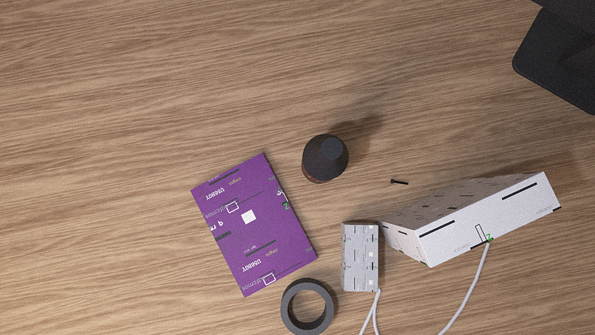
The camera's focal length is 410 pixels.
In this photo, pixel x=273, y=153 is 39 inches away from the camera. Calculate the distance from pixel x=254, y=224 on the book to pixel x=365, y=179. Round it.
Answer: 11 inches
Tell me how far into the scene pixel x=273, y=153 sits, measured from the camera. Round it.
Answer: 39 inches
